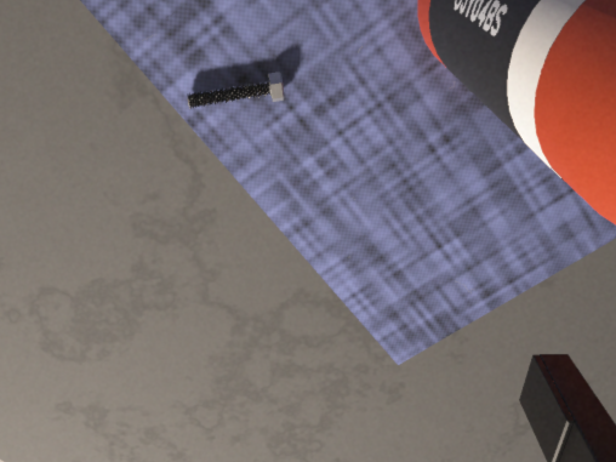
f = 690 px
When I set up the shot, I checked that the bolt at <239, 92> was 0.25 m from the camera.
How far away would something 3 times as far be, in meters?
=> 0.75
